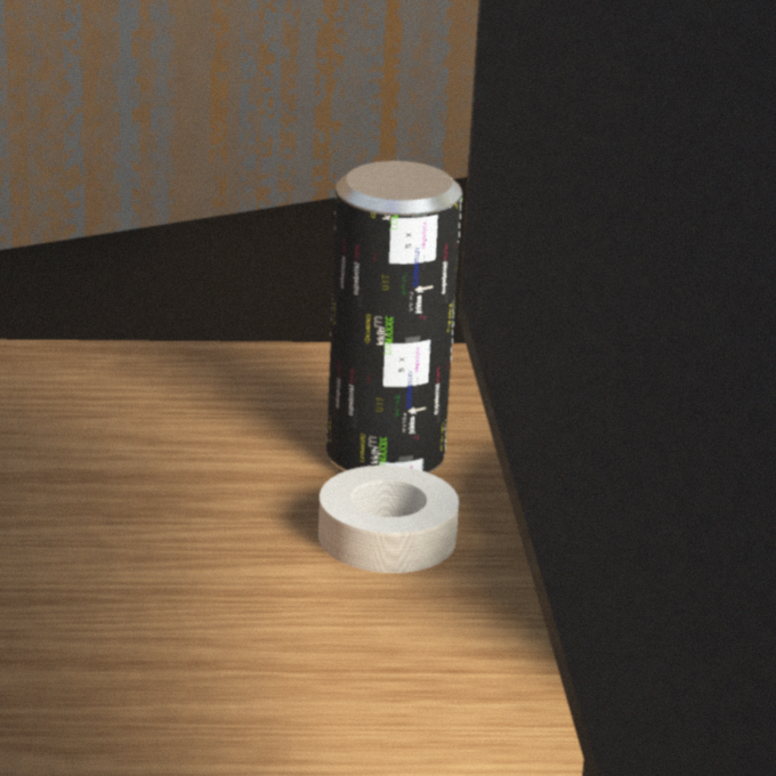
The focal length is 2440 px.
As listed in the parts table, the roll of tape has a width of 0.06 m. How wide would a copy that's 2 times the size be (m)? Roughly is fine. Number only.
0.12

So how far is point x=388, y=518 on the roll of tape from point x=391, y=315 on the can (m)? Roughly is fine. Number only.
0.09

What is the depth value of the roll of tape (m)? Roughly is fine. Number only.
1.06

